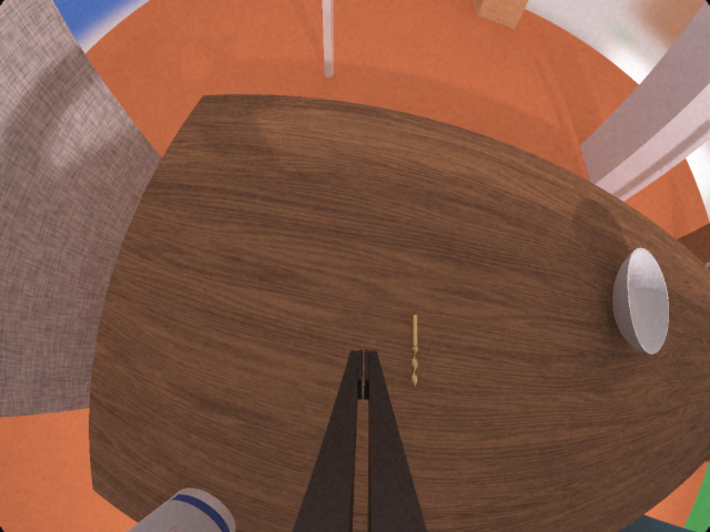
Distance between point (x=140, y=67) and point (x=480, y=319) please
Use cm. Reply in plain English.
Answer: Measured in 3D, the distance from point (x=140, y=67) to point (x=480, y=319) is 272.4 centimeters.
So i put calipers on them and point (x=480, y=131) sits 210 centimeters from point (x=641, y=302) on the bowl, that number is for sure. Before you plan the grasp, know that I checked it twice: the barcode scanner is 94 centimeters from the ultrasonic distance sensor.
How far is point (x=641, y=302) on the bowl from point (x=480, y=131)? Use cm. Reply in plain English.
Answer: From point (x=641, y=302) on the bowl to point (x=480, y=131) it is 210 centimeters.
